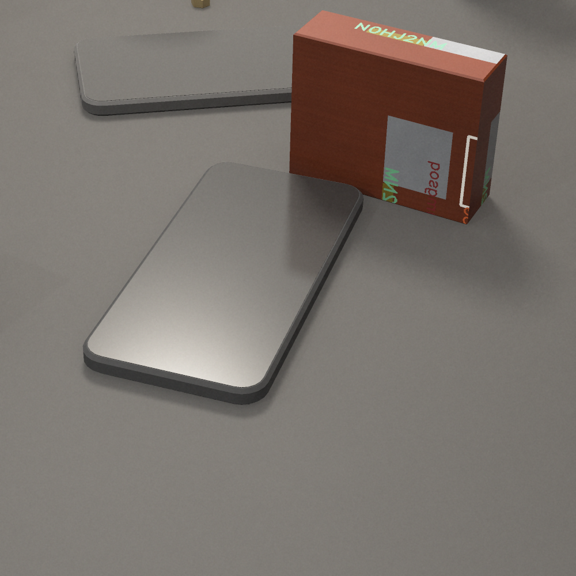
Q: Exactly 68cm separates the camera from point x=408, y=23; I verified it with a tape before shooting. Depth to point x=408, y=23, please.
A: 68cm
